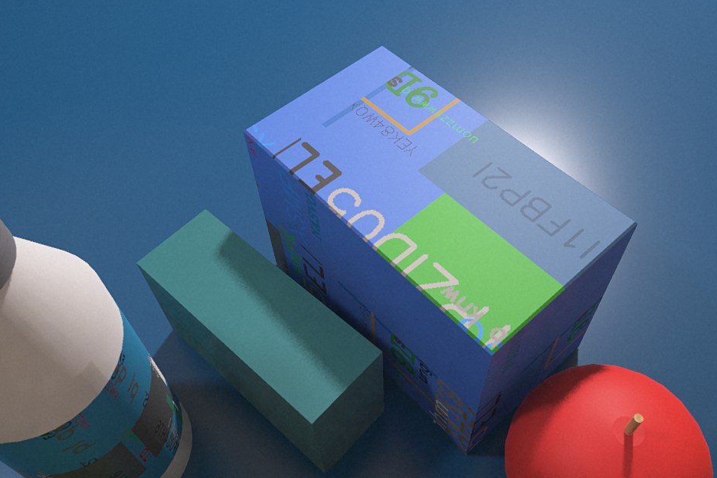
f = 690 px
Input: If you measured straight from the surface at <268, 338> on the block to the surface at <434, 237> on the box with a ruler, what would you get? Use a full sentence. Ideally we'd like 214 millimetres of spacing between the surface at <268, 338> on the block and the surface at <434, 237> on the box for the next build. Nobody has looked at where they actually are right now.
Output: The straight-line distance between the surface at <268, 338> on the block and the surface at <434, 237> on the box is 65 millimetres.
